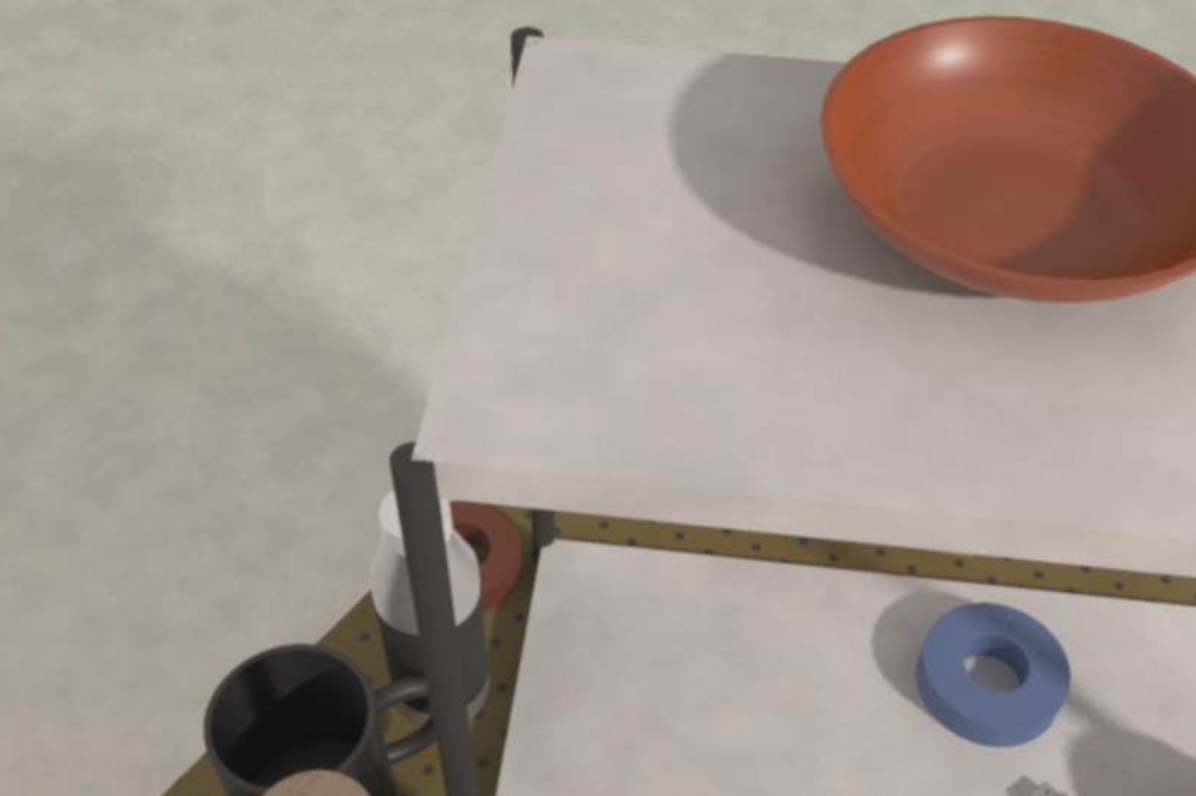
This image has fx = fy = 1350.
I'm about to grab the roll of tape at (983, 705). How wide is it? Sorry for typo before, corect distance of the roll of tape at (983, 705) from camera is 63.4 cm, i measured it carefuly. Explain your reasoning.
Depth: about 63.4 cm (your figure)
Endpoints: (923, 640), (1058, 708)
Size in pixels = sqrt((1058 - 923)^2 + (708 - 640)^2) = 151 px
Actual size = depth * size in pixels / focal length = 63.4 * 151 / 1350 = 7.1 cm
